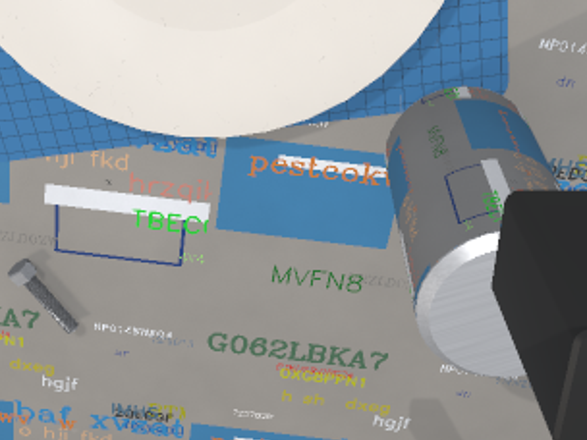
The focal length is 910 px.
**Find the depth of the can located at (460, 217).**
approx. 32.6cm

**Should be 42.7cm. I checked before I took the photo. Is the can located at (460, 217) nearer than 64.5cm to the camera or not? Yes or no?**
yes

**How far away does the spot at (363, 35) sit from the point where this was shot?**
approx. 50.3cm

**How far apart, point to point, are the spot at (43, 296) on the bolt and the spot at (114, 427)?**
approx. 13.9cm

